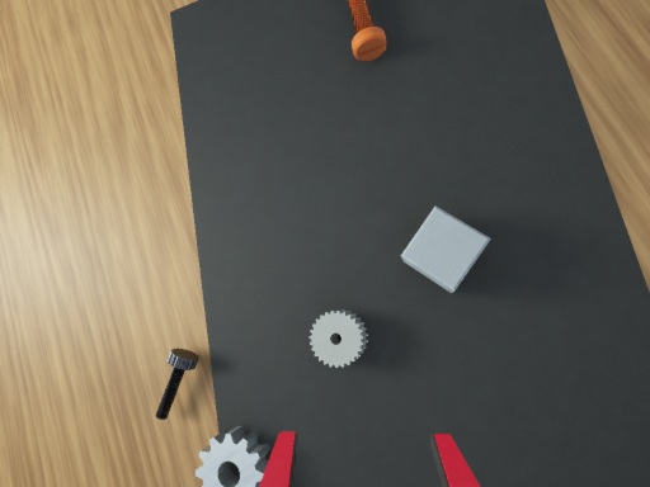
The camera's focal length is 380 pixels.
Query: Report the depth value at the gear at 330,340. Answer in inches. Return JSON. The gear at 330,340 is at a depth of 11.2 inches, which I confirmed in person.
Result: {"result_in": 11.2}
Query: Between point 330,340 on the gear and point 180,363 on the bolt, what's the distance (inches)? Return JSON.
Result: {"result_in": 5.2}
